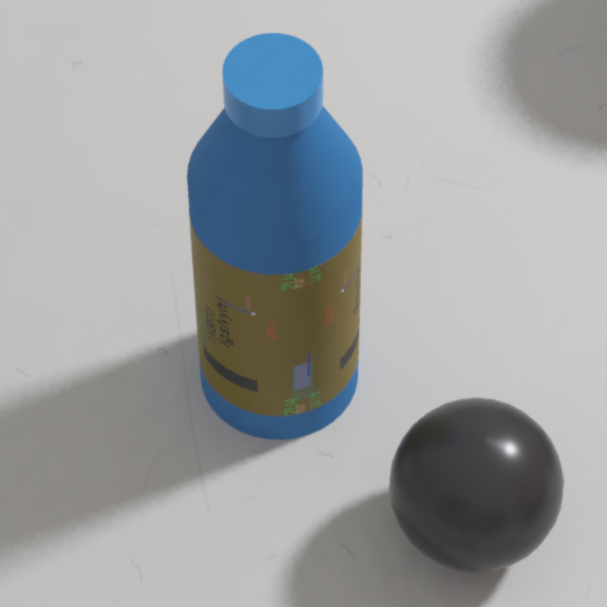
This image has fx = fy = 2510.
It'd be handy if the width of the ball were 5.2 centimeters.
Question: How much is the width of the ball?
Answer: 5.6 centimeters

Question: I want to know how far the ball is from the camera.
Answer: 78.6 centimeters

